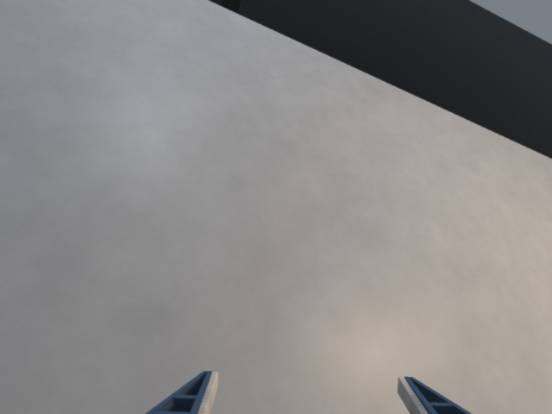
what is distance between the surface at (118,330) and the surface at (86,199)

0.148 meters

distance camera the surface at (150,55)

0.548 meters

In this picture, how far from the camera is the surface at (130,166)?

0.437 meters

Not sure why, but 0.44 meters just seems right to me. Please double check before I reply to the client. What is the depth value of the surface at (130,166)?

0.437 meters

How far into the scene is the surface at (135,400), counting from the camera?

0.318 meters

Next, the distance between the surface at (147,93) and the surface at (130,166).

0.13 meters

